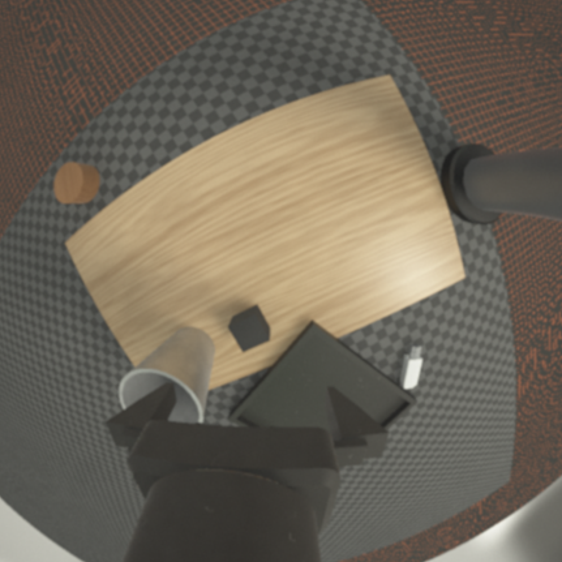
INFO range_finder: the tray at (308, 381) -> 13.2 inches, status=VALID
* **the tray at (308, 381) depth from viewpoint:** 13.2 inches.
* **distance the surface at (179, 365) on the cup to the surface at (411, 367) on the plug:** 11 inches.
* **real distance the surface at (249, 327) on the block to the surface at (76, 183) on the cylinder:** 10.3 inches.
